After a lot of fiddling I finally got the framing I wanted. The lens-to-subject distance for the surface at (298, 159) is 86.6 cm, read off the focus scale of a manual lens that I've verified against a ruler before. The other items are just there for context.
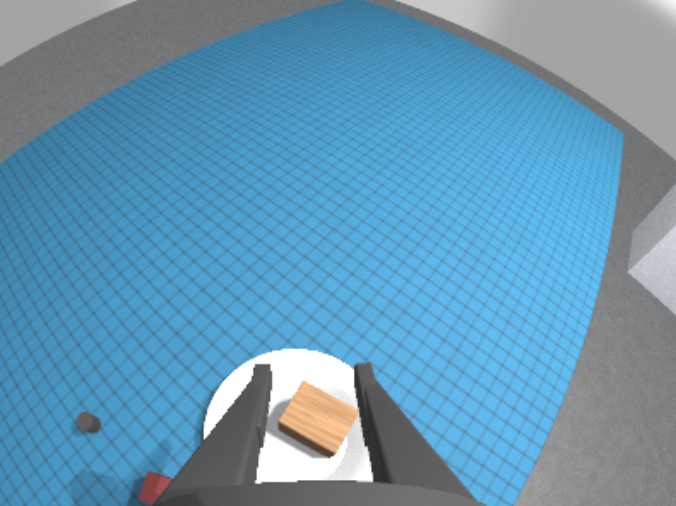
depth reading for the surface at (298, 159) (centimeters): 86.6
